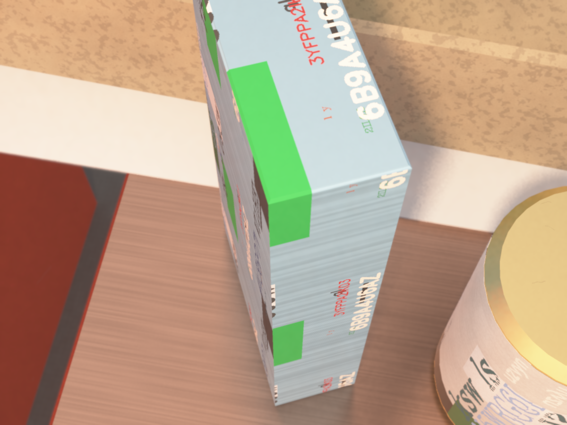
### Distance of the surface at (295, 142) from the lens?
20 centimeters.

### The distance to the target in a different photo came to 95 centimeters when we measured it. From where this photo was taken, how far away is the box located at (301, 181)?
19.5 centimeters.

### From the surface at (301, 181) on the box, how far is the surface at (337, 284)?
6.4 centimeters.

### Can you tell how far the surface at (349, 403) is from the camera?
35.6 centimeters.

